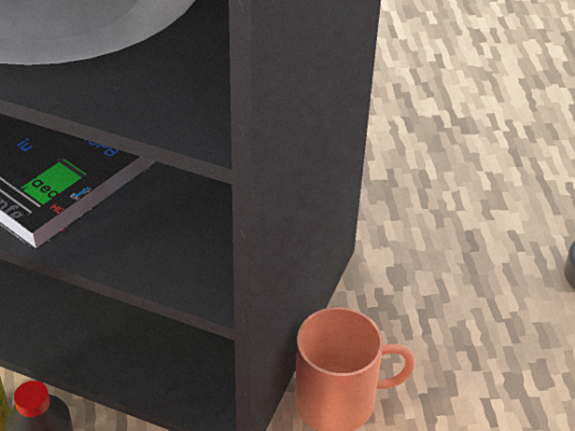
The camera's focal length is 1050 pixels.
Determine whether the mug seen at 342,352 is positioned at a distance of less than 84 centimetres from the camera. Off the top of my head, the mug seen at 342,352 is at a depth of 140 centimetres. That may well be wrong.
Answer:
nope
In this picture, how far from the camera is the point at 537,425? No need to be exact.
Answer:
about 108 centimetres
